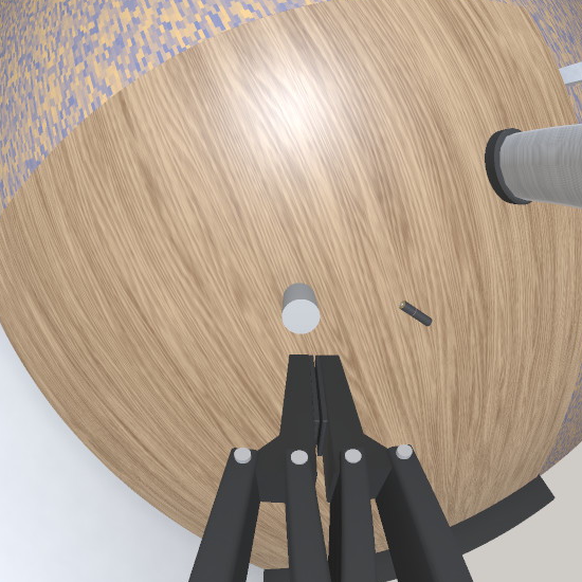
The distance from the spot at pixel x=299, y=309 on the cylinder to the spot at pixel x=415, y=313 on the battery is 5 inches.
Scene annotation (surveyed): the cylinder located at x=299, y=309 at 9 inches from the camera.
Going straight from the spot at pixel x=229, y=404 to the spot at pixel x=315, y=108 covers 14 inches.
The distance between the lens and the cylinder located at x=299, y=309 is 9 inches.
